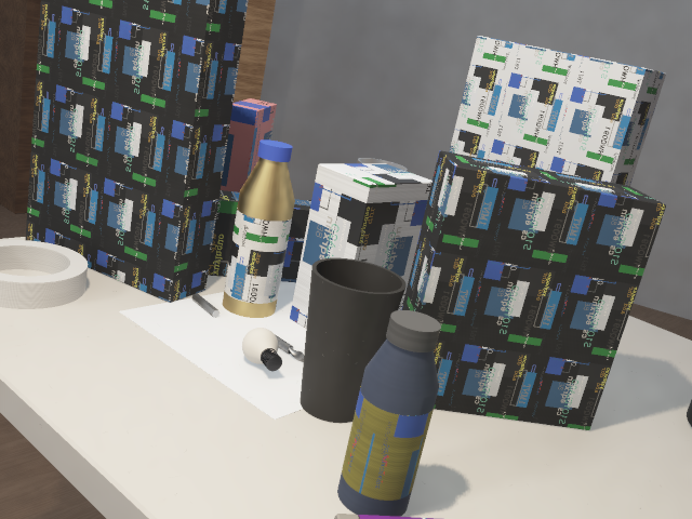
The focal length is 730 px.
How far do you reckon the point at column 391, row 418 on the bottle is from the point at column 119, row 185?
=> 39.1 centimeters.
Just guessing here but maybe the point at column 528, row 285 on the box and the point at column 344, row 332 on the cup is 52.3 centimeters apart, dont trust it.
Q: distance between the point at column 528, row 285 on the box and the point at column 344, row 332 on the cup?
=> 15.3 centimeters.
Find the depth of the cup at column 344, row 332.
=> 51 centimeters.
